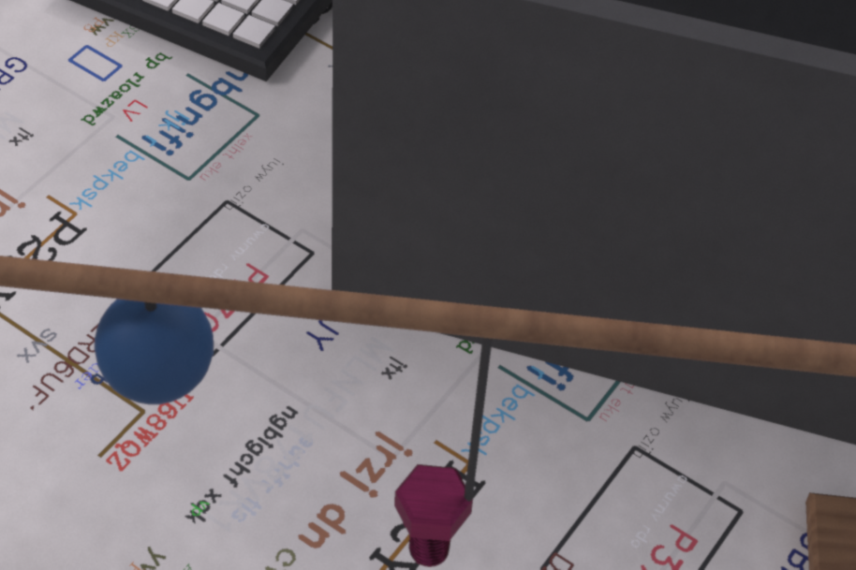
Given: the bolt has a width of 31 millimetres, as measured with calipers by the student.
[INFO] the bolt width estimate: 31 millimetres.
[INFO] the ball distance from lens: 660 millimetres.
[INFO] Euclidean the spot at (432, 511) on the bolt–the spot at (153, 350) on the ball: 153 millimetres.
